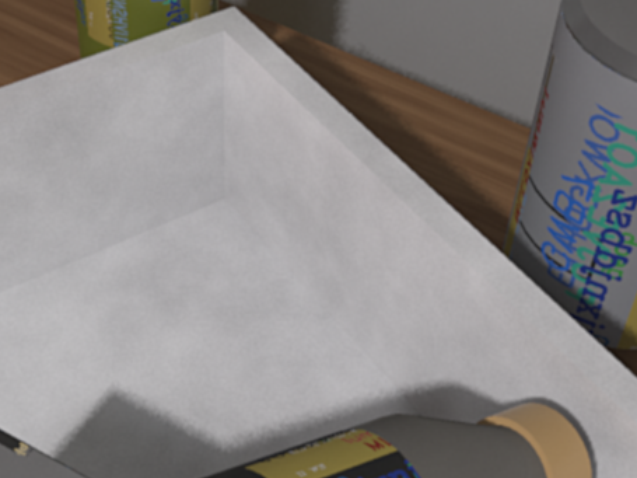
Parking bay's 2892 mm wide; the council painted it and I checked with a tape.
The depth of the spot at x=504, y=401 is 331 mm.
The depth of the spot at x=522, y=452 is 282 mm.
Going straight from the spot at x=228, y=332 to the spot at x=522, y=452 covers 137 mm.
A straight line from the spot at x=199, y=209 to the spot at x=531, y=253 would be 119 mm long.
